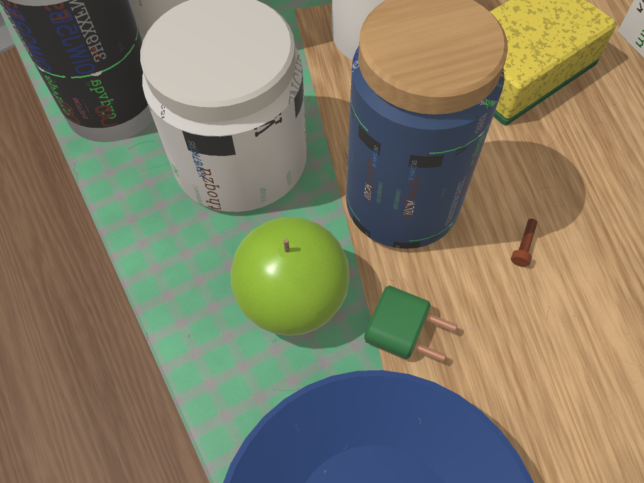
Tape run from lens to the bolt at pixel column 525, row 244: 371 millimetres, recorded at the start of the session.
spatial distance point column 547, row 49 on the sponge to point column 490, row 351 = 200 millimetres.
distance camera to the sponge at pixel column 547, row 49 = 405 millimetres.
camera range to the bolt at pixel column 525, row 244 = 371 millimetres.
